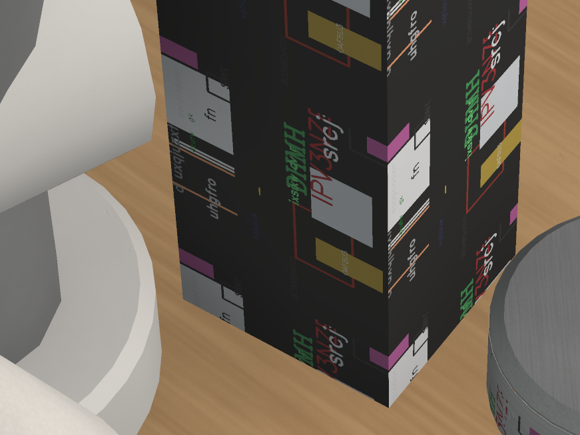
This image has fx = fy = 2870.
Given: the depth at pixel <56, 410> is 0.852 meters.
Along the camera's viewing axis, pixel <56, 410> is 0.852 meters out.
